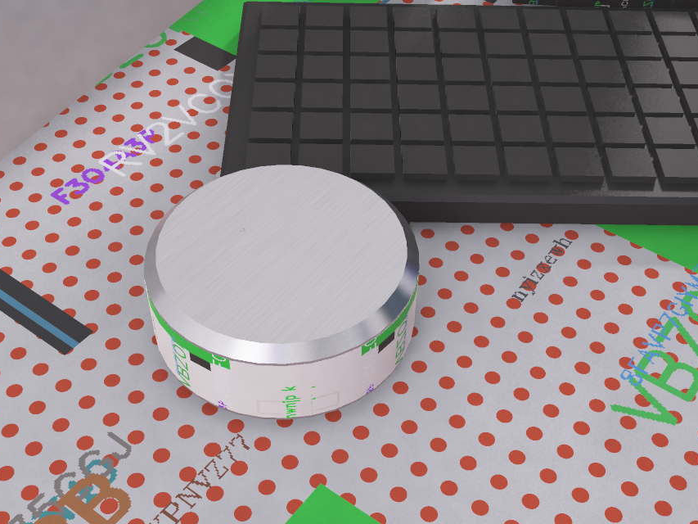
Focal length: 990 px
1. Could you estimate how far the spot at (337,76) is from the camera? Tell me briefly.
It's 15.6 in away.
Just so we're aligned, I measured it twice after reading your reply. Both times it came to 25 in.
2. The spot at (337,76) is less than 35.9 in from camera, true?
yep
